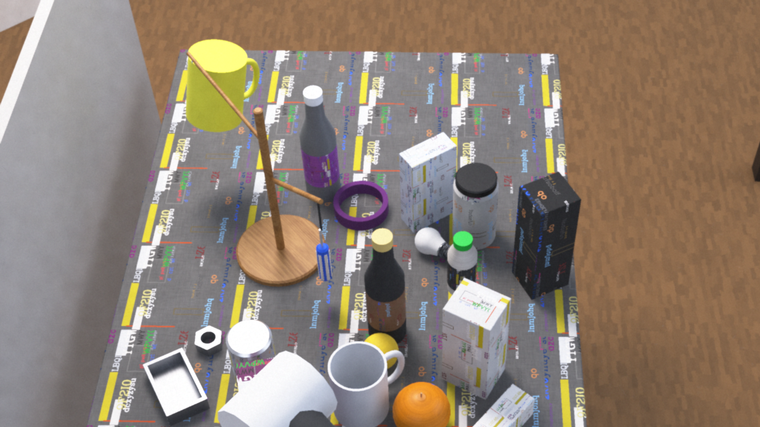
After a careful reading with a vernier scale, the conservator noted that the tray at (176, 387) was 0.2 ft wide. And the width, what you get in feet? 0.2 ft
